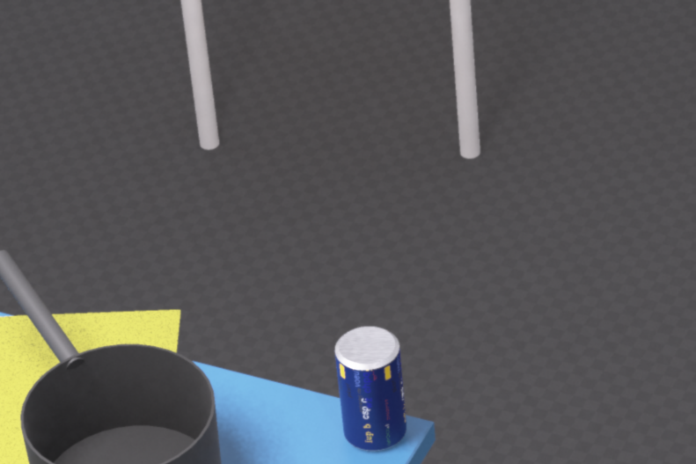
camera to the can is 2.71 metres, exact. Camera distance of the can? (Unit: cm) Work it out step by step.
Depth = 271.0 cm (given)
No estimate is needed, so the answer is 271.0 cm.
